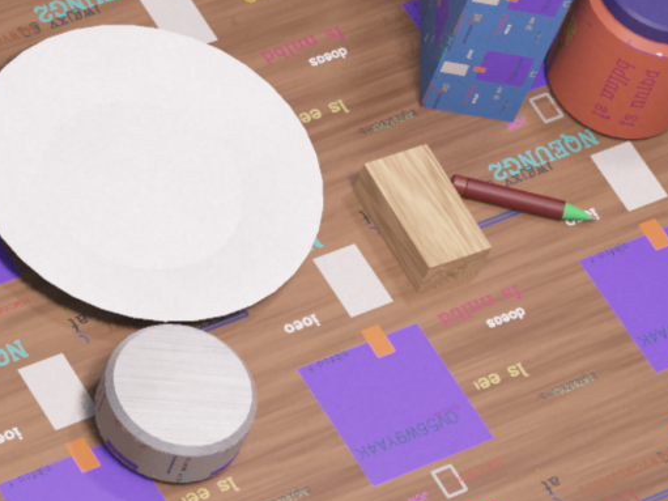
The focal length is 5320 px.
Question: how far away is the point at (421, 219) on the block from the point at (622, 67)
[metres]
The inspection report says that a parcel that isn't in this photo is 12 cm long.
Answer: 0.15

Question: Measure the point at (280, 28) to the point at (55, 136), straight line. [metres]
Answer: 0.17

